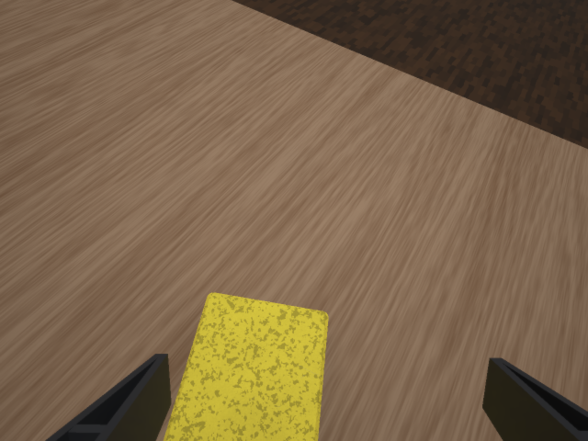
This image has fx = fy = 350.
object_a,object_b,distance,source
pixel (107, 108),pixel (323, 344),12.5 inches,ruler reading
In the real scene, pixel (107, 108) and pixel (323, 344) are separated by 12.5 inches, point to point.
